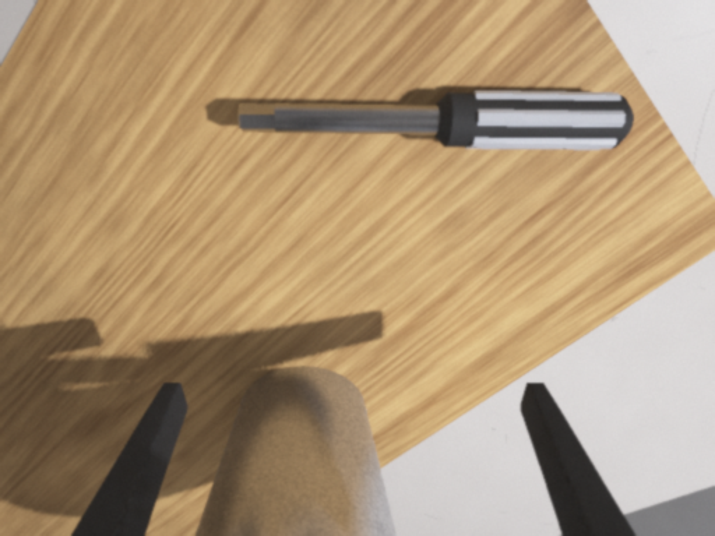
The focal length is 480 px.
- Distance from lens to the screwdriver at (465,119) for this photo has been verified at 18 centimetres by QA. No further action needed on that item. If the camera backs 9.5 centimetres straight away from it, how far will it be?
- 27.5 centimetres
